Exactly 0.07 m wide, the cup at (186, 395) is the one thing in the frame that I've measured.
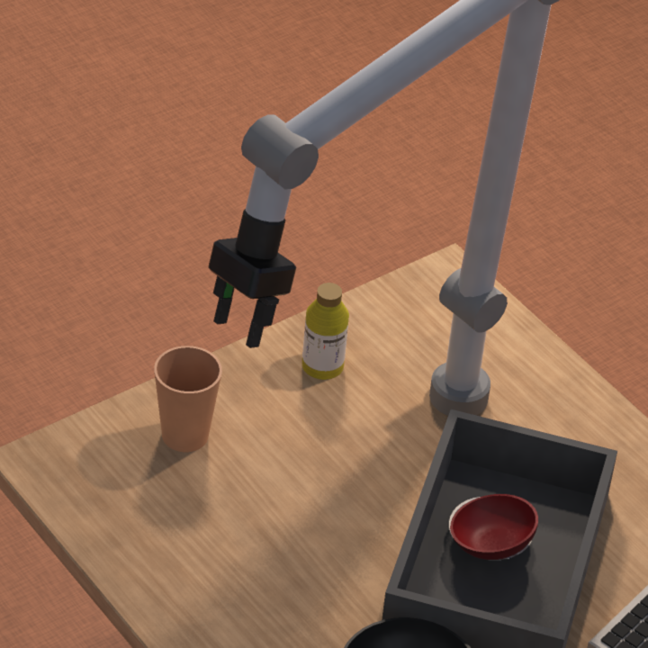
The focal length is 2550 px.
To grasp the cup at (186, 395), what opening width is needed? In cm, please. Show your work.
True size: about 7.0 cm (from the question)
No estimate is needed, so the answer is 7.0 cm.
